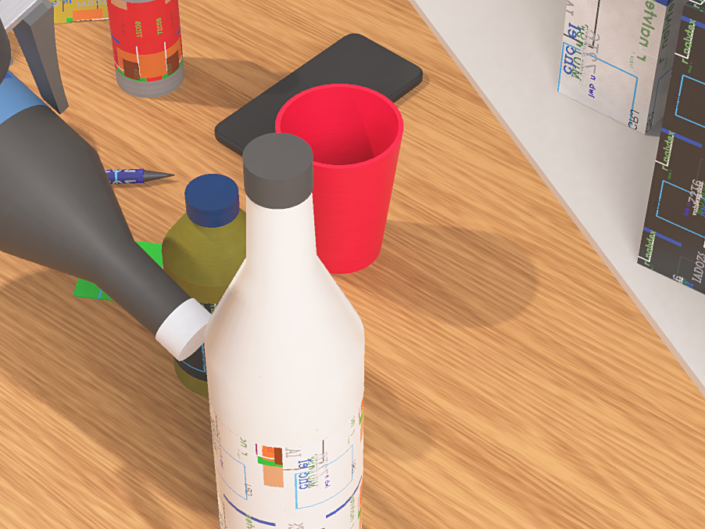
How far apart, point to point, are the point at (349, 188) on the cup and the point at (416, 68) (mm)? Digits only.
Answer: 226
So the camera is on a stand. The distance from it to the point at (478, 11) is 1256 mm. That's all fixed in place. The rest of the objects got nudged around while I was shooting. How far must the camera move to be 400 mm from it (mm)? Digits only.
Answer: 856
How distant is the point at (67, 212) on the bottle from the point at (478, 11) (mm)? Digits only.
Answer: 476
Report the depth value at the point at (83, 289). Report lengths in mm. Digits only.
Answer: 1062
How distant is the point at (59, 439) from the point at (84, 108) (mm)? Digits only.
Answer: 299
